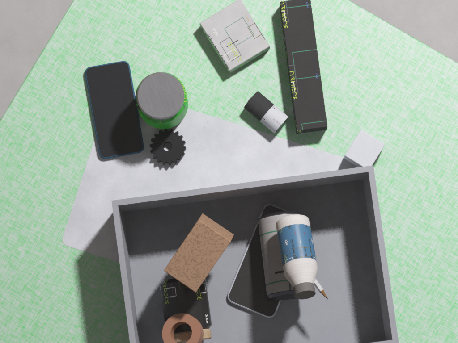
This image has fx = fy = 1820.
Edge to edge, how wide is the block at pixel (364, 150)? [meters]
Just about 0.04 metres.

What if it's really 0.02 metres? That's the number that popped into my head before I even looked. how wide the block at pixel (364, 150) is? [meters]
Around 0.04 metres across.

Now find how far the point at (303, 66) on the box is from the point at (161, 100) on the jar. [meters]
Around 0.23 metres, point to point.

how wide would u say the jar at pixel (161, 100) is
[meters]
0.07 metres wide.

